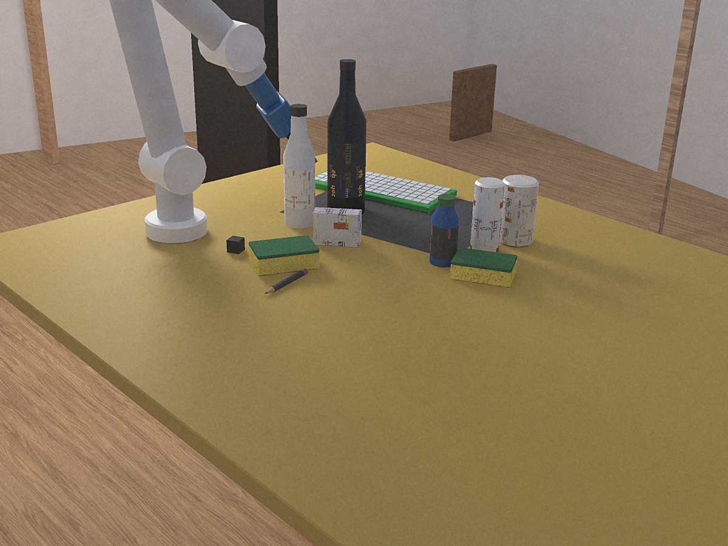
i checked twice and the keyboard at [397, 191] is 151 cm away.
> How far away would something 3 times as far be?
453 cm
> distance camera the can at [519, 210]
130.7 cm
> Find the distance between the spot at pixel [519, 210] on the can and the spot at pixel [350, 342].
38.3 cm
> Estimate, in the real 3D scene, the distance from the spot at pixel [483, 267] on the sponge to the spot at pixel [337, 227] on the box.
23.2 cm
